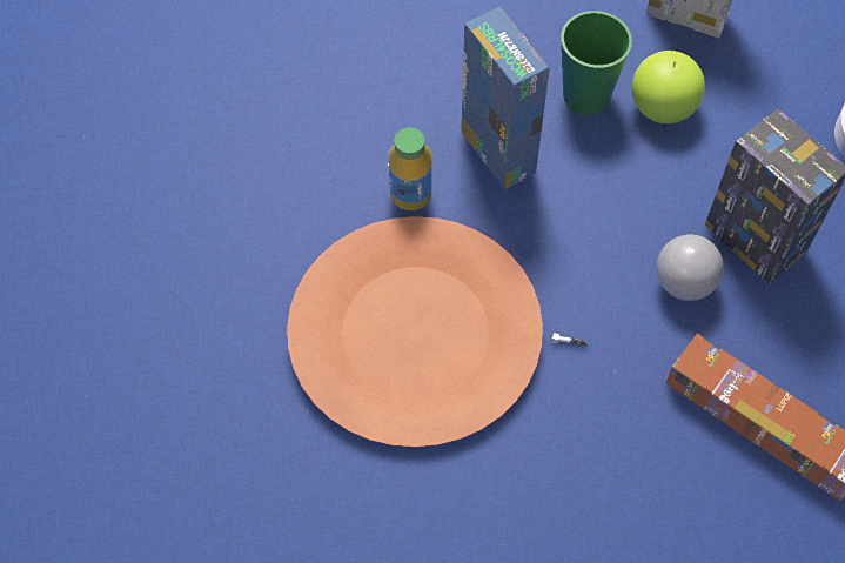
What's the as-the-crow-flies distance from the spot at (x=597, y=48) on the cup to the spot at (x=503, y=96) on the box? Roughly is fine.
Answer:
~0.2 m.
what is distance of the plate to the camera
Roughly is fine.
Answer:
~1.3 m.
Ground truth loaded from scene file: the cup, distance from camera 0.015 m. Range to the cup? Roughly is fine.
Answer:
Roughly 1.4 m. The 0.015 m figure must have the wrong number or unit.
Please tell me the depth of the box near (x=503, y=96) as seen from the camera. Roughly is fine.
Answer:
~1.2 m.
